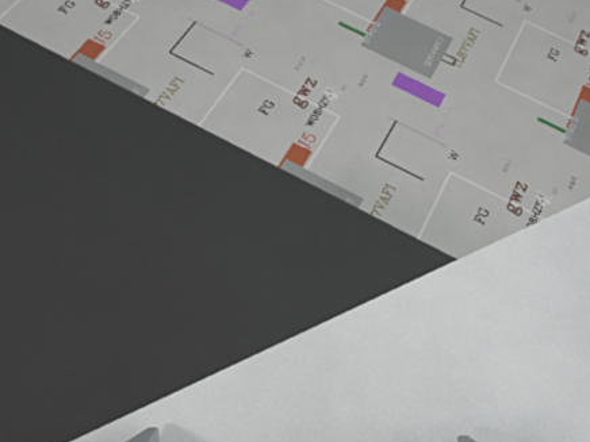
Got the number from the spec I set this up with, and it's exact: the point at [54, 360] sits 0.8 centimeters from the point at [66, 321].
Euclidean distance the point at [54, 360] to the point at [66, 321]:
0.8 centimeters
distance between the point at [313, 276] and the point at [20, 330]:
5.9 centimeters
